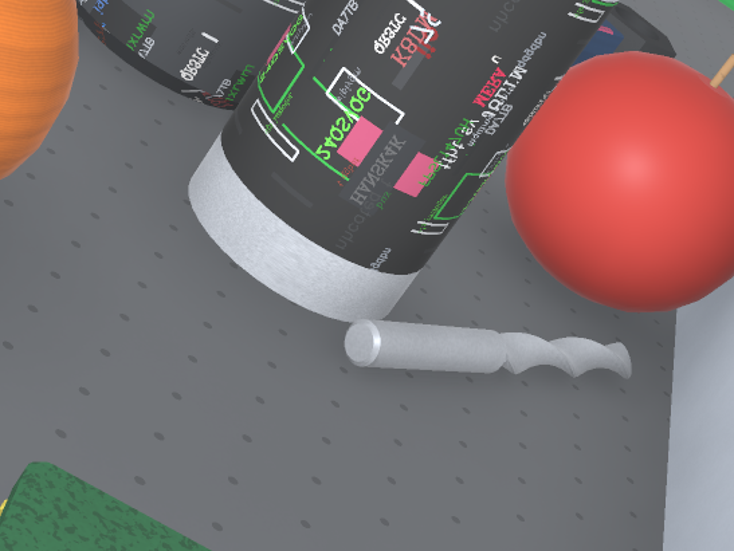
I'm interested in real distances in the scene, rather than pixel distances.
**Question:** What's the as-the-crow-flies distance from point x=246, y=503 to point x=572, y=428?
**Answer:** 128 mm.

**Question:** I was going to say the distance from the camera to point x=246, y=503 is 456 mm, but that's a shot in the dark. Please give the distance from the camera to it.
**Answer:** 299 mm.

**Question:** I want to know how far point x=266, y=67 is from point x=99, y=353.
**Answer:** 93 mm.

